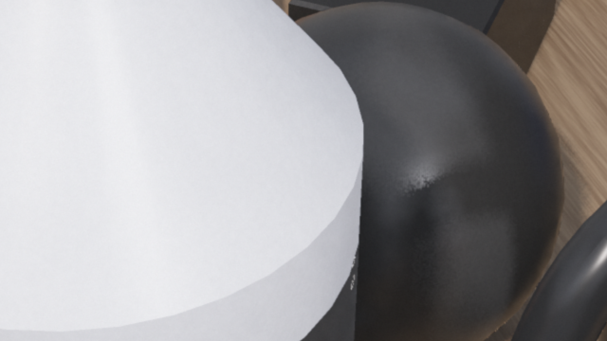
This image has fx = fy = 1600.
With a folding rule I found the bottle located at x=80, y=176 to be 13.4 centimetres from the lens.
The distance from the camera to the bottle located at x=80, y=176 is 13.4 centimetres.
